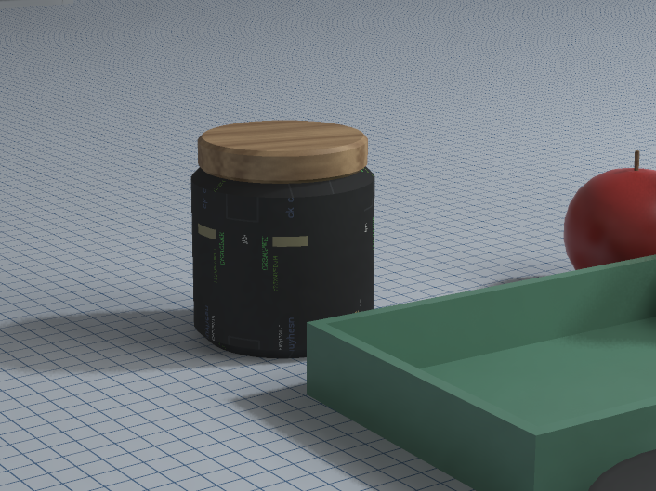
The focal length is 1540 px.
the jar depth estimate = 691 mm
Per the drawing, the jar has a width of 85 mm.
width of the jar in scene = 85 mm
